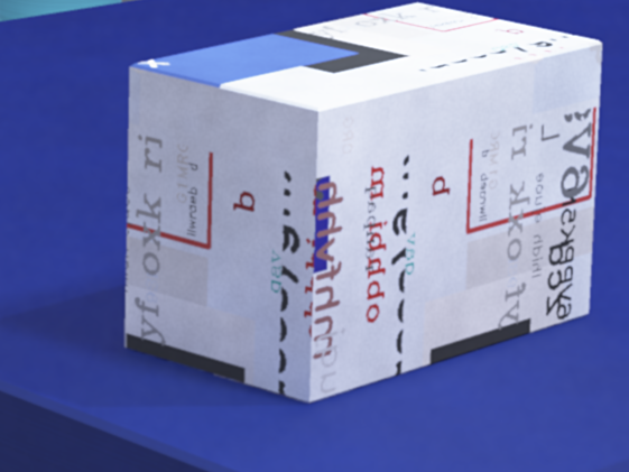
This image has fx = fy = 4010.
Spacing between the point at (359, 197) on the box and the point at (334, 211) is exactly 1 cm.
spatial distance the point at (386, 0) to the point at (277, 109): 51 cm
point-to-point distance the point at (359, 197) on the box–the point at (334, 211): 1 cm
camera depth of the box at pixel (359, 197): 106 cm
